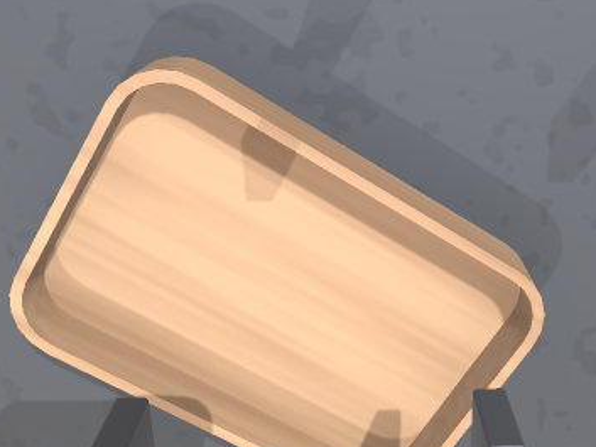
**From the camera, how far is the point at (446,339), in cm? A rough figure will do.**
Depth: 21cm.

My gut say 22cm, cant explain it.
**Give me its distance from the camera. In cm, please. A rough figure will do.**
About 21cm from the camera.

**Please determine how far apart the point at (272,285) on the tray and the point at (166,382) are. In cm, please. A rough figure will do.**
Approximately 4cm.

